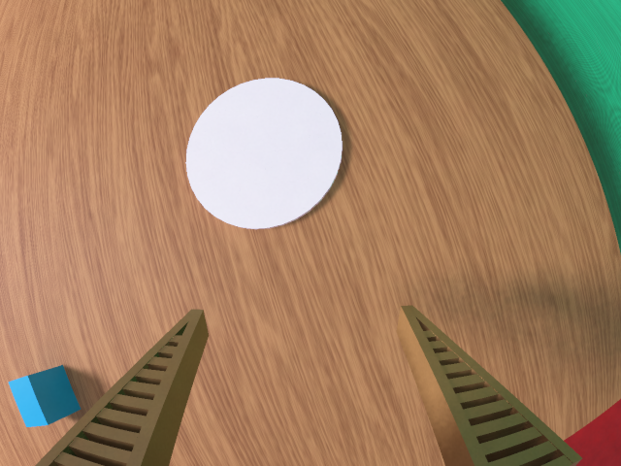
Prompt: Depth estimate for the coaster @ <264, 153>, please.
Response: Roughly 18.1 cm from the viewpoint.

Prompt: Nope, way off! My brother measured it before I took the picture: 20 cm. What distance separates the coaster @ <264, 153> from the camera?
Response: The stated value is 20 cm.

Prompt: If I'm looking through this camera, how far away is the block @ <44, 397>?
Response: 17.1 cm.

